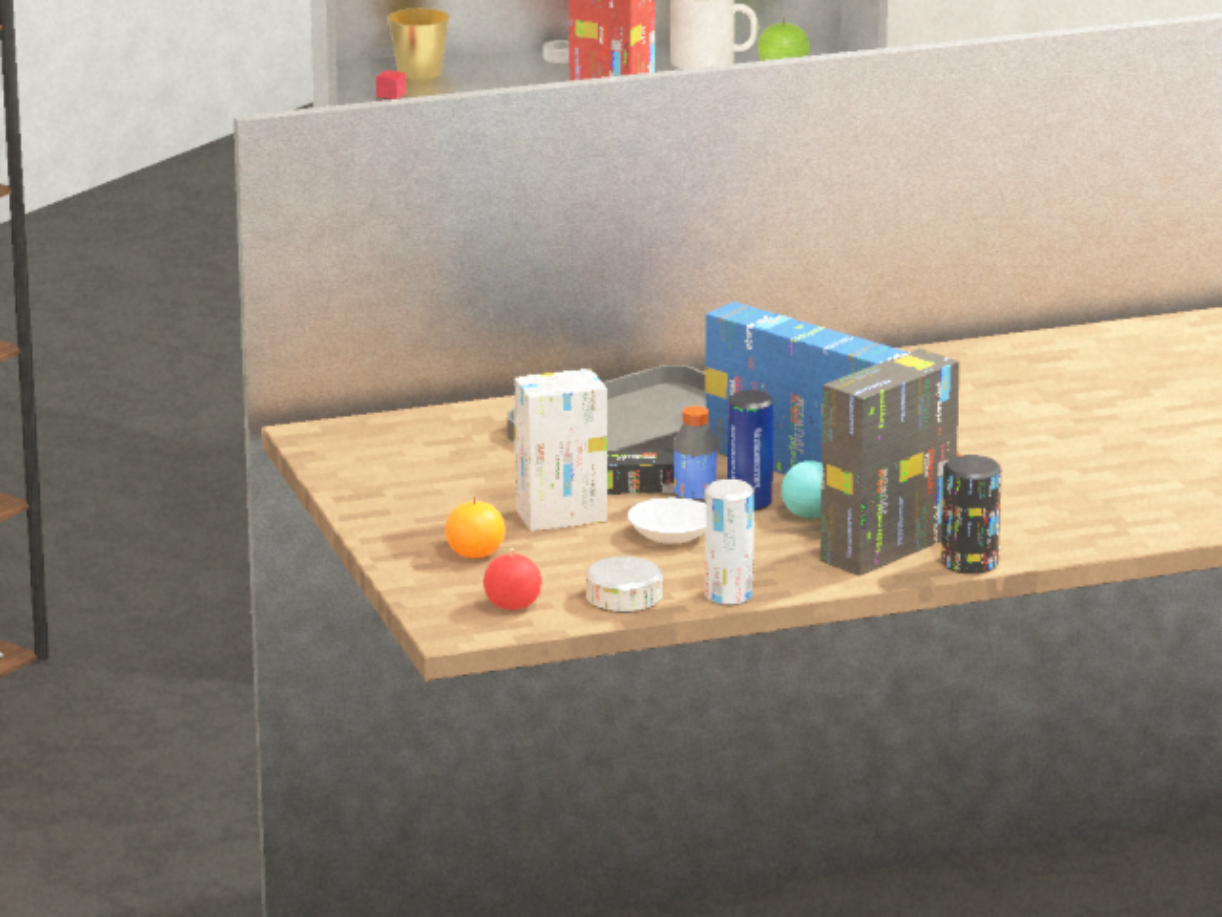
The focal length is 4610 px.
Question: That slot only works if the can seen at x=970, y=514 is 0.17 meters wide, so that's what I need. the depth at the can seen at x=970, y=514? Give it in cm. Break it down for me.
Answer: Physical size ≈ 6.4 cm
Edge pixels: (941, 513), (999, 515)
Size in pixels = √((999 - 941)² + (515 - 513)²) = 58 px
Depth = focal length × physical size / size in pixels = 4610 × 6.4 / 58 = 508.7 cm
